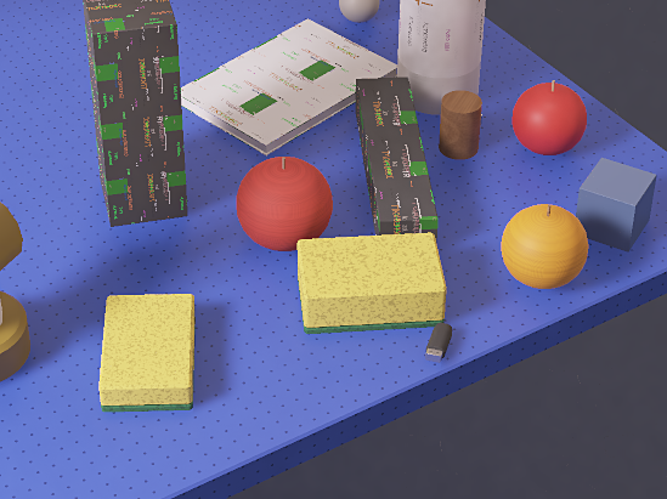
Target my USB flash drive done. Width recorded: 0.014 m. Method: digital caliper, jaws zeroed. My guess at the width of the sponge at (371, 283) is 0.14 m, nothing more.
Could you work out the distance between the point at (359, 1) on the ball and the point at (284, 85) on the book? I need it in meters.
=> 0.14 m.
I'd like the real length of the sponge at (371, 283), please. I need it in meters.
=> 0.11 m.
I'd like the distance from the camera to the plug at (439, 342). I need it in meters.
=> 1.28 m.
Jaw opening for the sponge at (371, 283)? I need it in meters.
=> 0.08 m.
